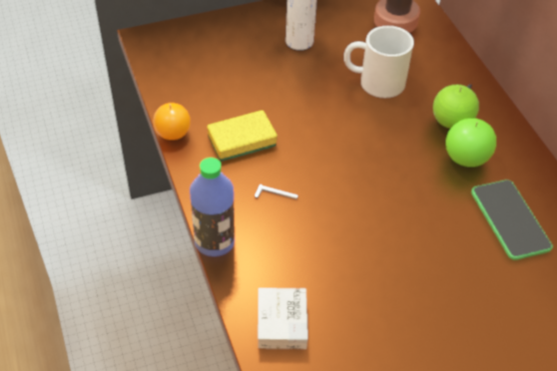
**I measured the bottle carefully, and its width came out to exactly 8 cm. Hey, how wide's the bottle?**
8 cm

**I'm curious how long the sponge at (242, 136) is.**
14 cm

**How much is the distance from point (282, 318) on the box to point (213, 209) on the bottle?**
24 cm

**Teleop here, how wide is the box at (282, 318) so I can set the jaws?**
9 cm

